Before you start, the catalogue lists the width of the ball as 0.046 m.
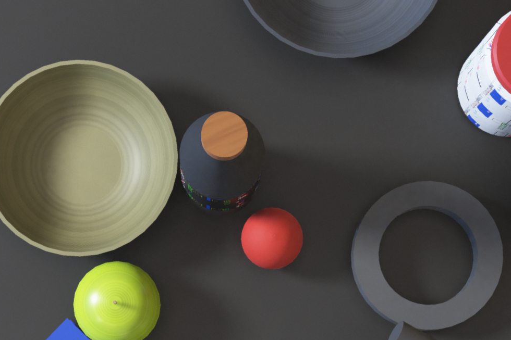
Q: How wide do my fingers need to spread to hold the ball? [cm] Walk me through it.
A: Actual size = 4.6 cm, as given
There's nothing to calculate: the width is 4.6 cm.
